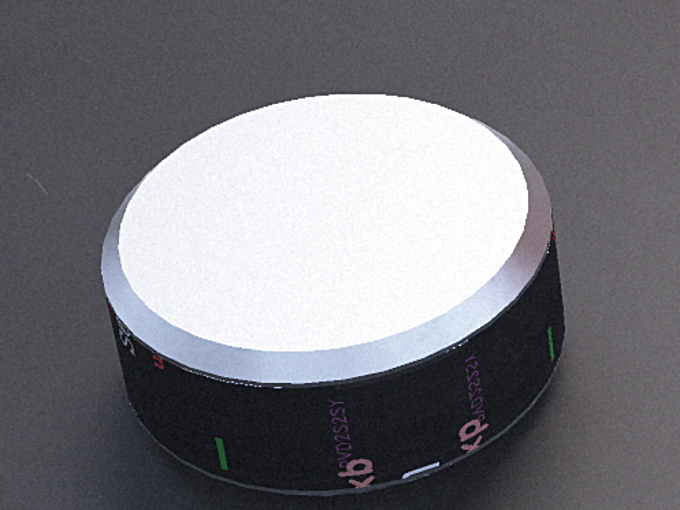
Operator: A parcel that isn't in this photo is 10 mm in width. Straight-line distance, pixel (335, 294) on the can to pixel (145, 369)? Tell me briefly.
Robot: Measured point to point, pixel (335, 294) on the can and pixel (145, 369) are 39 mm apart.
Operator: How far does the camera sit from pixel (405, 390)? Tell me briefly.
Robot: Relative to the camera, pixel (405, 390) sits at a depth of 631 mm.
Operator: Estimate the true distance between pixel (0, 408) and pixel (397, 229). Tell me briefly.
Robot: Measured in 3D, the distance from pixel (0, 408) to pixel (397, 229) is 89 mm.
